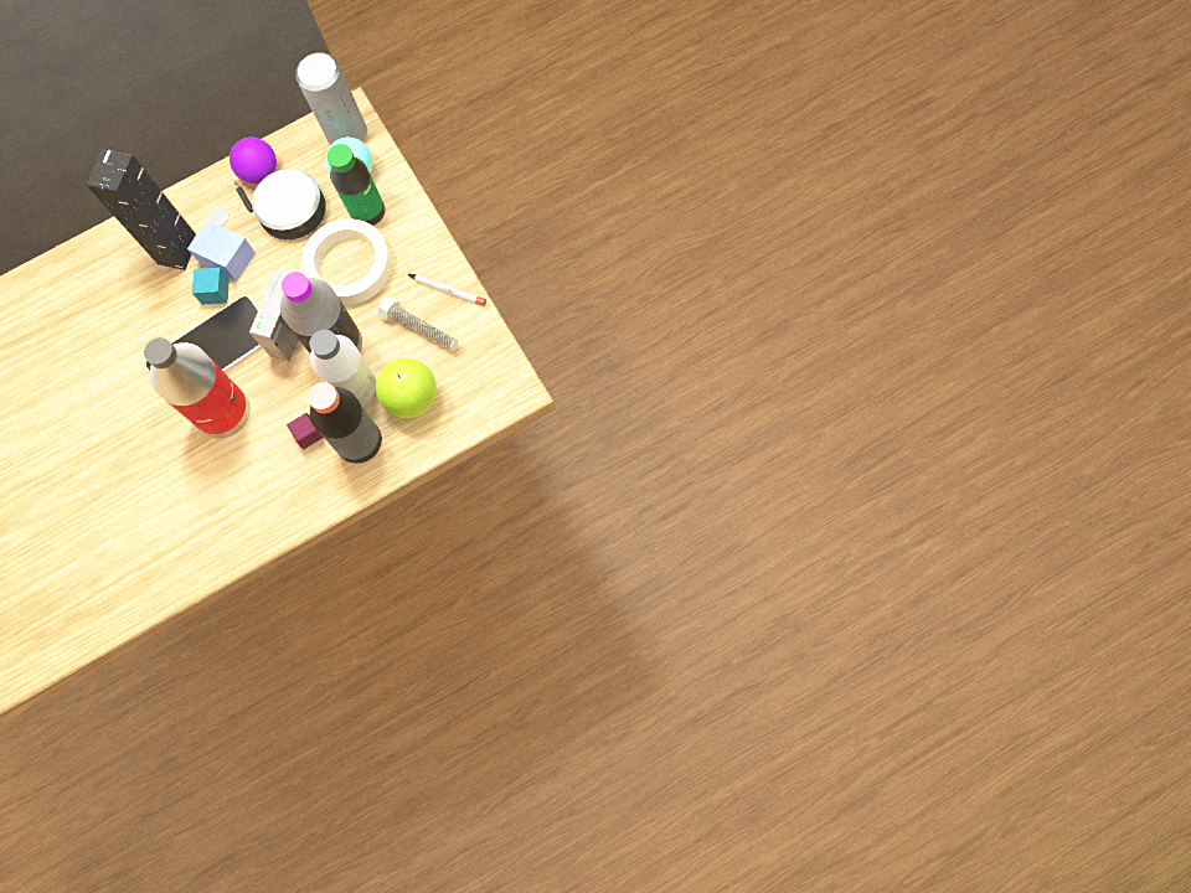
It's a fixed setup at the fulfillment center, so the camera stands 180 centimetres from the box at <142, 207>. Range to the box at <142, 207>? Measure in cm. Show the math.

Depth ≈ 180.0 cm, as given
There's nothing to calculate: the depth is 180.0 cm.
